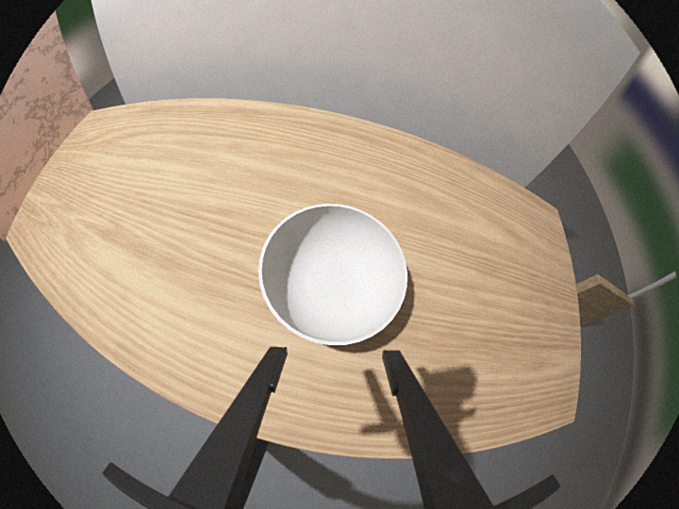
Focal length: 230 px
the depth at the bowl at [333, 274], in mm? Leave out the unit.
269
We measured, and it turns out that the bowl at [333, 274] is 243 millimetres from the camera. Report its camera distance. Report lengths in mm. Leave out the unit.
243
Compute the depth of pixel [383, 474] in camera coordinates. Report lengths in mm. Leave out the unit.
601
